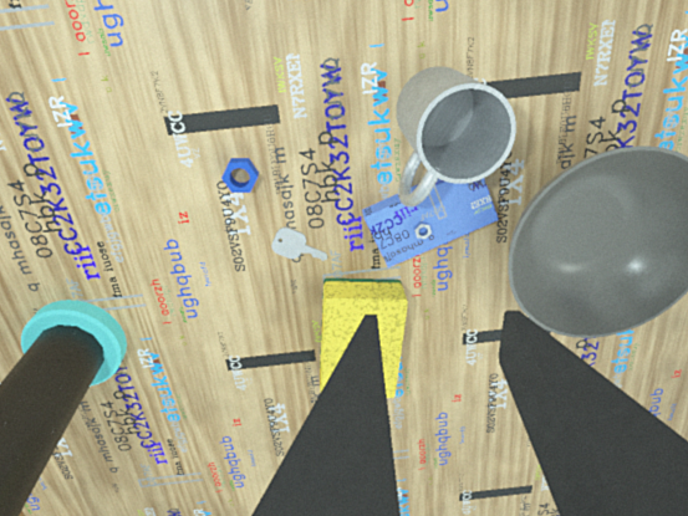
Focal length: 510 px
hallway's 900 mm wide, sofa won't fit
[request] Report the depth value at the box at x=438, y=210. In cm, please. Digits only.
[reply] 43.2
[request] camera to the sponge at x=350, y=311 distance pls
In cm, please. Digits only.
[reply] 45
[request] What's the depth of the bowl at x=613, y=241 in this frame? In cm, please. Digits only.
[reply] 47.4
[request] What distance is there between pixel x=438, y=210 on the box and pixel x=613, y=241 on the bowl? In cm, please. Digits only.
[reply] 17.8
